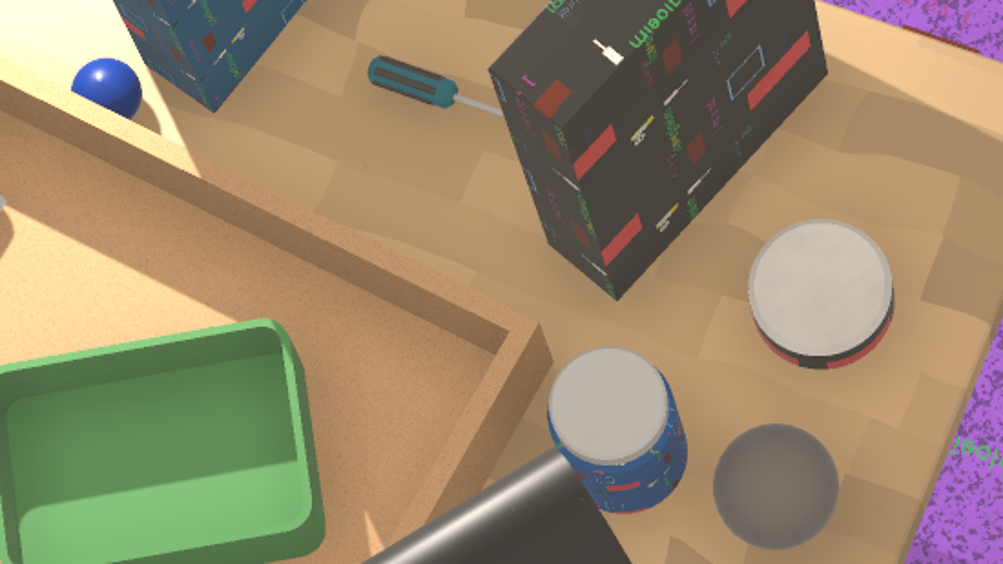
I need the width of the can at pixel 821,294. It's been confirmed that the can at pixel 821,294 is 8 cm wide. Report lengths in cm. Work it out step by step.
Real span ~ 8.0 cm, as given
So the width is 8.0 cm.
